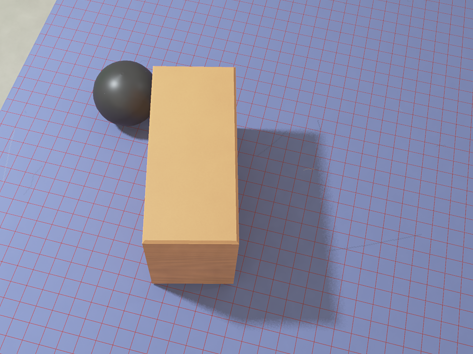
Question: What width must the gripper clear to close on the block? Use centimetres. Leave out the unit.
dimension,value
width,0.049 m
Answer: 4.9

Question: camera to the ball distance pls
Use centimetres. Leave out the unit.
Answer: 38.7

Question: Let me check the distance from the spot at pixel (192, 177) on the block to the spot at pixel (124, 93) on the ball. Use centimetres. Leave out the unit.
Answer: 9.3

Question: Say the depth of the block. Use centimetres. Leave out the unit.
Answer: 32.6

